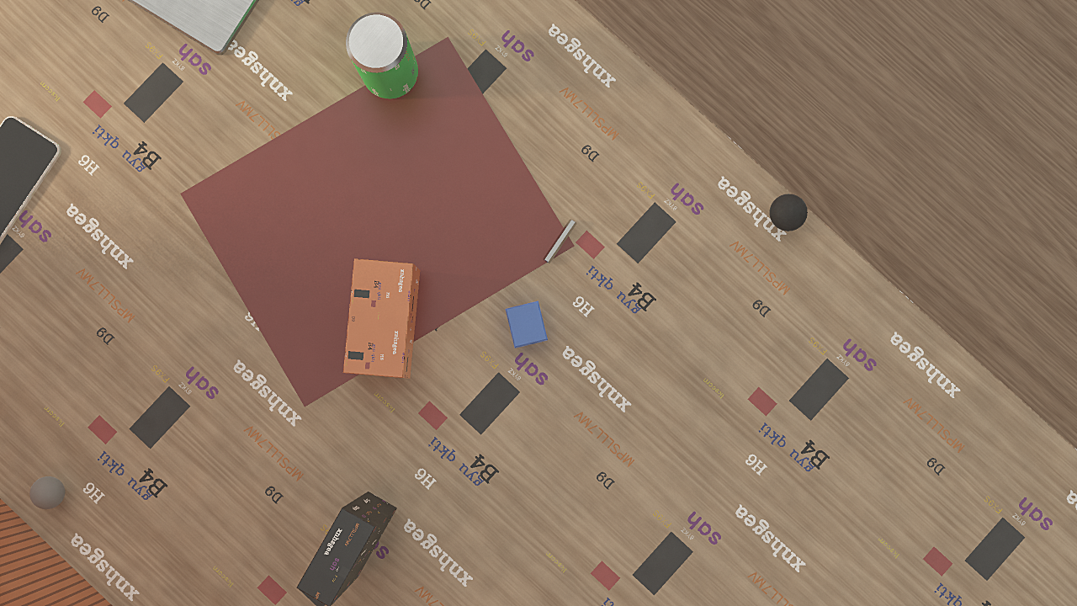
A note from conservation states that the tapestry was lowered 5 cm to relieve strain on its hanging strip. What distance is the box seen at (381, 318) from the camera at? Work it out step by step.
Physical size ≈ 7.3 cm
Edges: (348, 315), (415, 321)
Size in pixels = √((415 - 348)² + (321 - 315)²) = 67 px
Focal length ≈ 1160 px
Distance = focal length × physical size / size in pixels = 1160 × 7.3 / 67 = 126.4 cm
